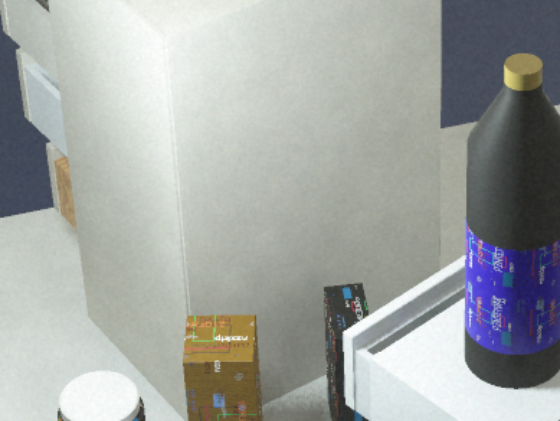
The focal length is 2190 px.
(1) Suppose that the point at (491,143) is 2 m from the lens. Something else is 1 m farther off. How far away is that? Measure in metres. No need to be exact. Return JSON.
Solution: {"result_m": 3}
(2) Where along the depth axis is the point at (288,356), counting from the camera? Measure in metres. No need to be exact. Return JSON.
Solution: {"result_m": 2.7}
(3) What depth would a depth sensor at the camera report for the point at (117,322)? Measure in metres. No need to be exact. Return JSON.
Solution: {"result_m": 2.8}
